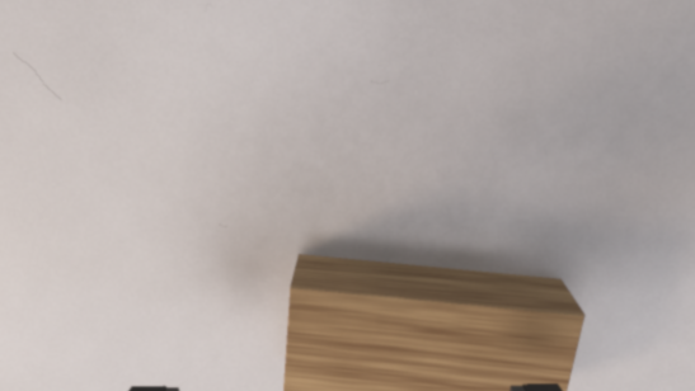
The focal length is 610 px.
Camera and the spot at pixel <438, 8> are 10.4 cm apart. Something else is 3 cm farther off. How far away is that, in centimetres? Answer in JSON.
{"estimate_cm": 13.4}

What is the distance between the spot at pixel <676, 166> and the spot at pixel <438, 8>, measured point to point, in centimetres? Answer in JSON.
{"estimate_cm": 5.2}

